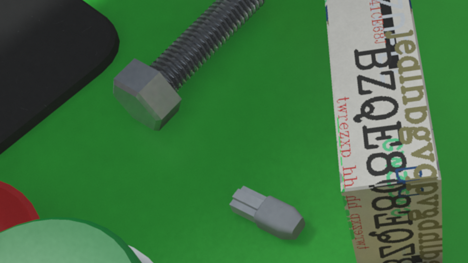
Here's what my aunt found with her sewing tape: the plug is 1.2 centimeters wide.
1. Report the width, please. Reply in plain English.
1.2 centimeters
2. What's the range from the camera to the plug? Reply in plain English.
The depth is 26.5 centimeters.
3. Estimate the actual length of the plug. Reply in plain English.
2.8 centimeters.
